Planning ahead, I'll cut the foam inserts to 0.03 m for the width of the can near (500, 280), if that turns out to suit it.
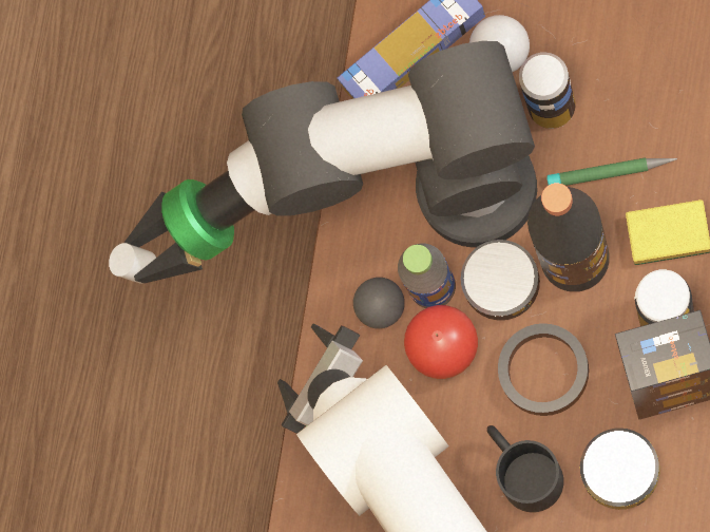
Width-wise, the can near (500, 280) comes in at 0.08 m.
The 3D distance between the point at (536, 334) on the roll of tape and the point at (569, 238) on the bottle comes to 0.21 m.
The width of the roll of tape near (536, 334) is 0.1 m.
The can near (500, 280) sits 3.38 m from the camera.
